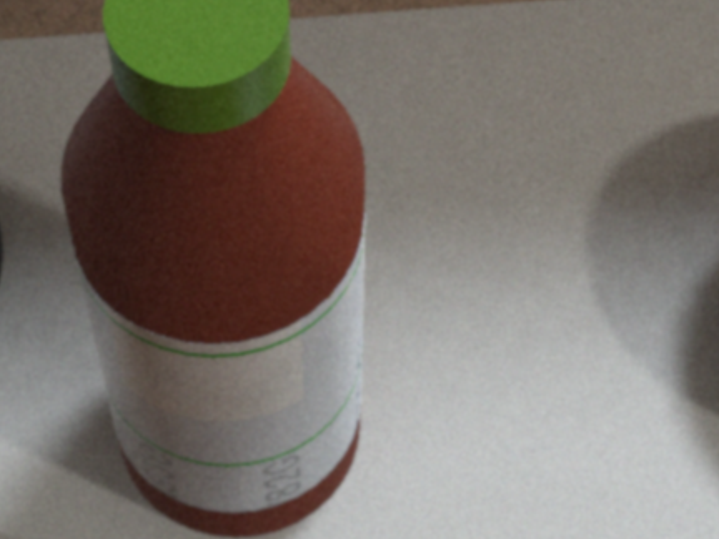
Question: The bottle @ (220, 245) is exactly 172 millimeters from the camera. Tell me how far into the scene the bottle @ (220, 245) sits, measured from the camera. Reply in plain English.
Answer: It's 172 millimeters, as stated.

